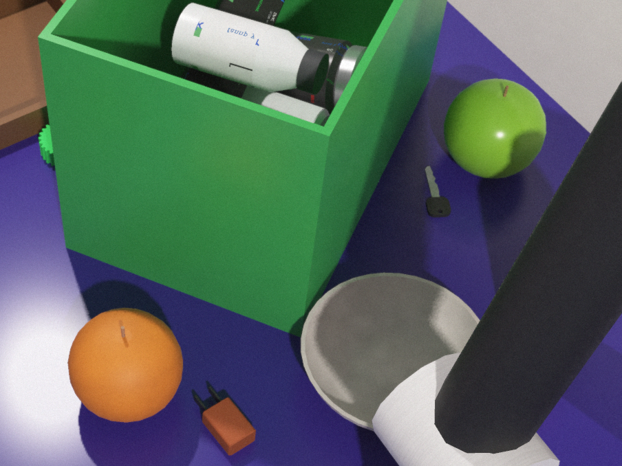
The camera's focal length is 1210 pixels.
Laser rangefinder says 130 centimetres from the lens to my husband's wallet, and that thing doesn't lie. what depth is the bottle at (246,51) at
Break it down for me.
Physical span ≈ 4.4 cm
Edge pixels: (241, 82), (259, 22)
Apparent span = √((259 − 241)² + (82 − 22)²) = 63 px
Distance = focal length × physical span / apparent span = 1210 × 4.4 / 63 = 84.5 cm
